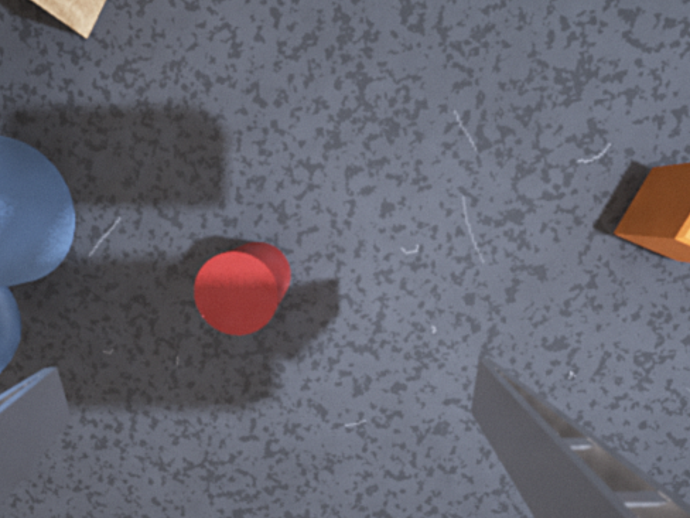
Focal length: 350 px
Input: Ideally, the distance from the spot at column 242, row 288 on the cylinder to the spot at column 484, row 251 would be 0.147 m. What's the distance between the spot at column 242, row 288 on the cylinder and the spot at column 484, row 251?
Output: 0.108 m.
